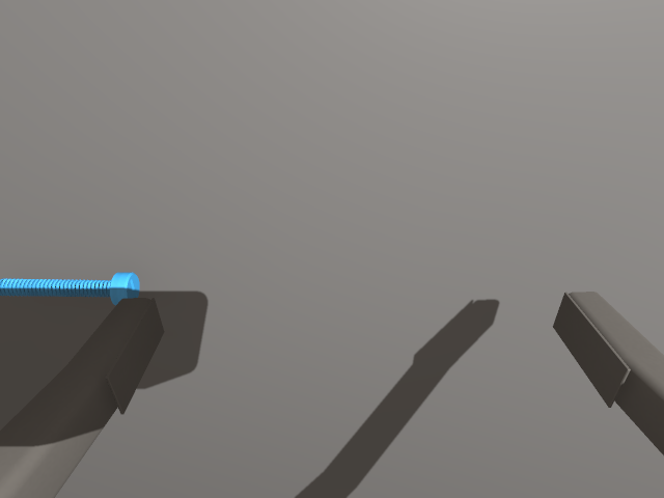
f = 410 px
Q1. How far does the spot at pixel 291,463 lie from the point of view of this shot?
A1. 0.178 m

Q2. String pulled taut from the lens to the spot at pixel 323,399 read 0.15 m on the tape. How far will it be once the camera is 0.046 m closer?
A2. 0.104 m

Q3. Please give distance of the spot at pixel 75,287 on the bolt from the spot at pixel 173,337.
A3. 0.033 m

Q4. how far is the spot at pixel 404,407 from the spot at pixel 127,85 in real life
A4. 0.135 m

